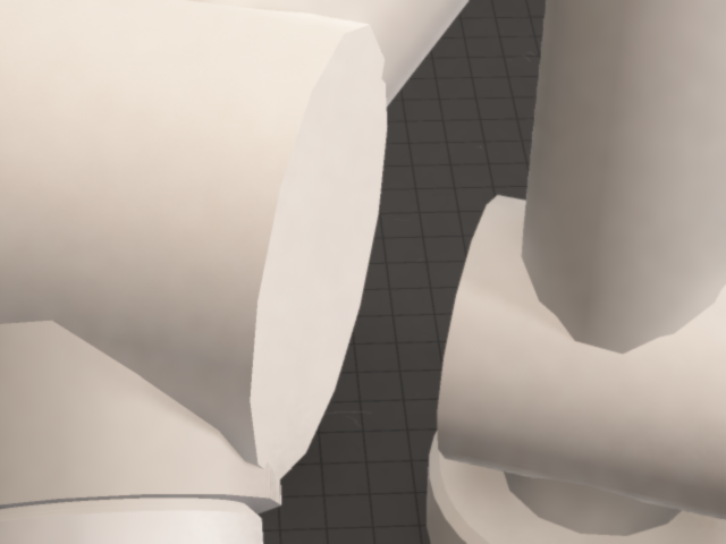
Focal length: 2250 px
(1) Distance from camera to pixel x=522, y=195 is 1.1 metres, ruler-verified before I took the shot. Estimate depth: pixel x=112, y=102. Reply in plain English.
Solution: The depth is 0.47 metres.
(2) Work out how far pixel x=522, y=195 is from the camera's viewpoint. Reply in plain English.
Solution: It's 1.1 metres, as stated.
